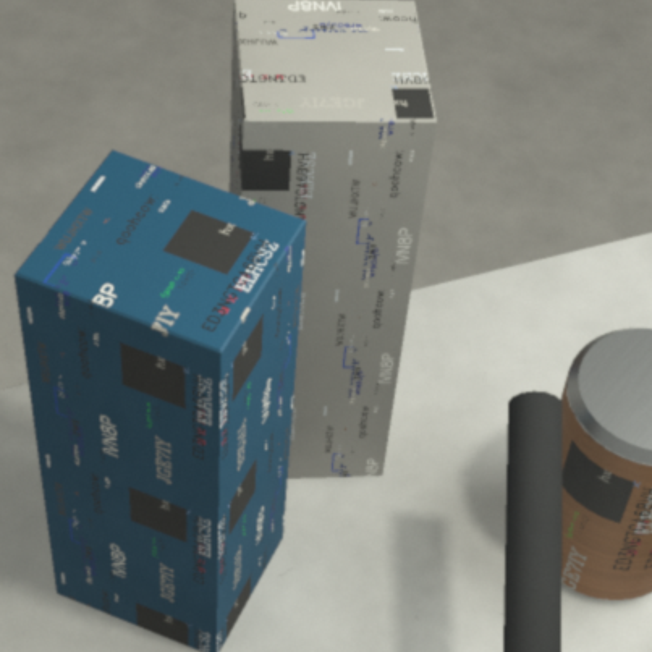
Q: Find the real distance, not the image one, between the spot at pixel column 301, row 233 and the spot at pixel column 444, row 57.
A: Just about 144.3 cm.
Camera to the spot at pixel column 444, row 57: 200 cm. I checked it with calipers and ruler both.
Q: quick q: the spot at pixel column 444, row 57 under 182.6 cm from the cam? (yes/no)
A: no
